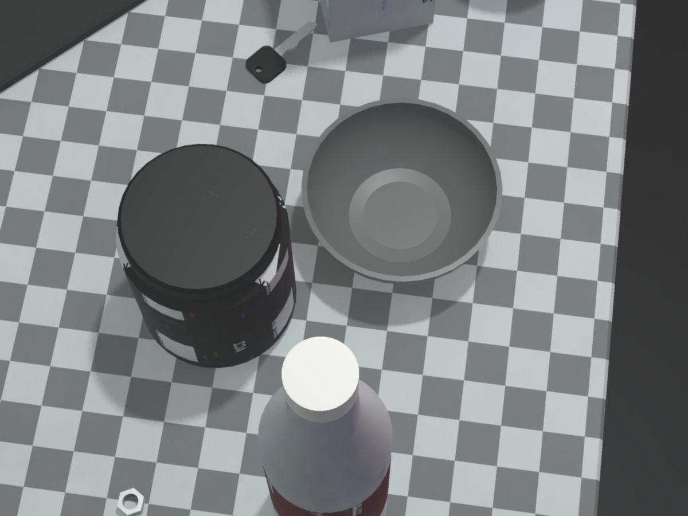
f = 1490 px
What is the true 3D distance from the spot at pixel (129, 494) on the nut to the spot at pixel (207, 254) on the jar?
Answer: 0.152 metres
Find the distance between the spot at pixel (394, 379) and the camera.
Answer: 0.817 metres
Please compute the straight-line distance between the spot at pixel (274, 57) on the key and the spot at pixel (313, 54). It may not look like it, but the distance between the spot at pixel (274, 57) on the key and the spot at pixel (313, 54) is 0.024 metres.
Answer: 0.024 metres
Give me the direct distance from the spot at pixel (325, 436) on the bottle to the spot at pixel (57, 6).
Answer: 0.407 metres
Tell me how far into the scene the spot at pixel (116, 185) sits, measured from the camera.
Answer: 0.878 metres
